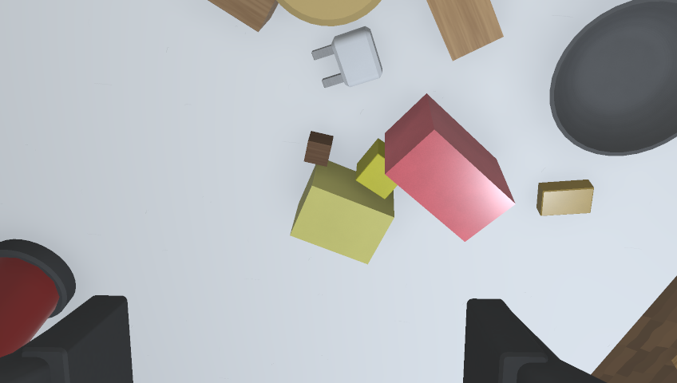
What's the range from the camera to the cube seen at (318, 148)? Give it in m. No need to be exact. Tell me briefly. Close to 0.4m.
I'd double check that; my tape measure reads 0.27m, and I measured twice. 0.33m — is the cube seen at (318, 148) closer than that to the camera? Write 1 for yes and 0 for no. 1
